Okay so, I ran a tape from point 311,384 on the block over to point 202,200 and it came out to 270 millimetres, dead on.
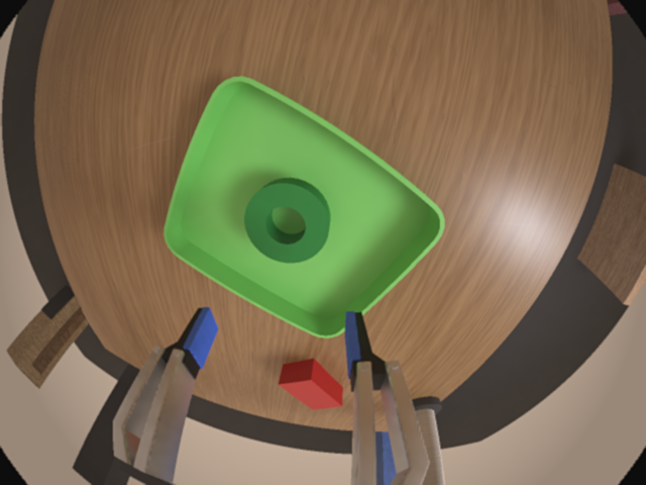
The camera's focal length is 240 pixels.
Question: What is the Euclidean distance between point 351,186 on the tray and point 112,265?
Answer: 380 millimetres

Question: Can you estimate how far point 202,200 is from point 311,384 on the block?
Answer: 270 millimetres

